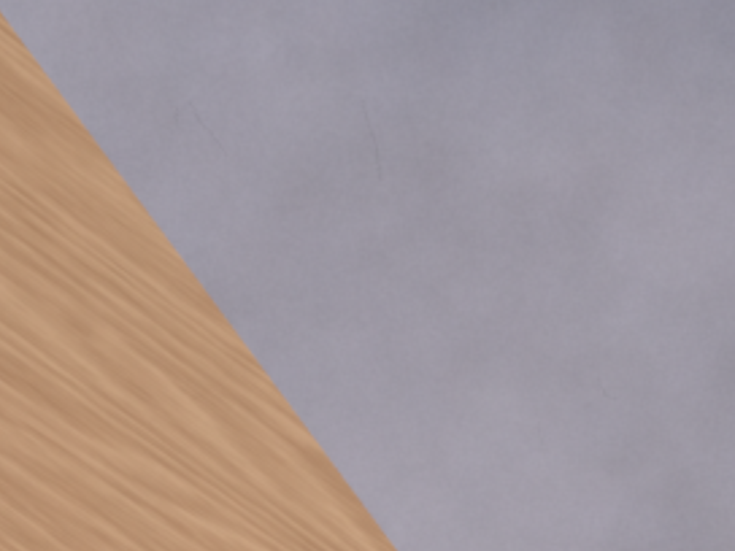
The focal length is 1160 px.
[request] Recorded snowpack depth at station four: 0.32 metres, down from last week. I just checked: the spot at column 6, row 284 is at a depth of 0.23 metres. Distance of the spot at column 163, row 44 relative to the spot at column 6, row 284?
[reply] roughly 0.057 metres
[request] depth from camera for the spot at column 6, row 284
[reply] 0.23 metres
